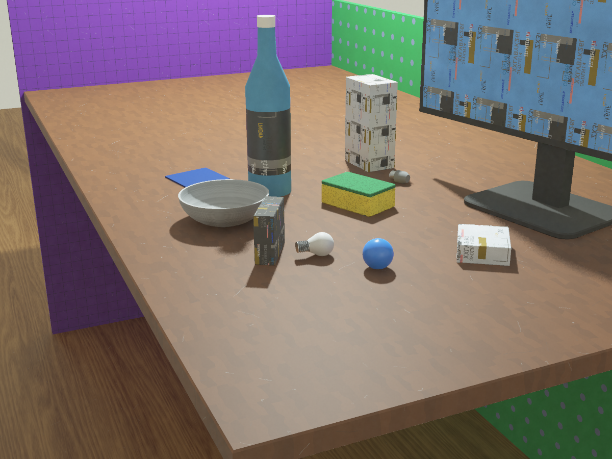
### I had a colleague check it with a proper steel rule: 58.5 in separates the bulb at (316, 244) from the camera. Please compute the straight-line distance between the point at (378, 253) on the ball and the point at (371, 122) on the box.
It comes to 23.9 in.

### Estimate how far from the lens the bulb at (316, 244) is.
The camera is 58.5 in from the bulb at (316, 244).

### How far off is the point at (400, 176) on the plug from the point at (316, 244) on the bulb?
18.8 in

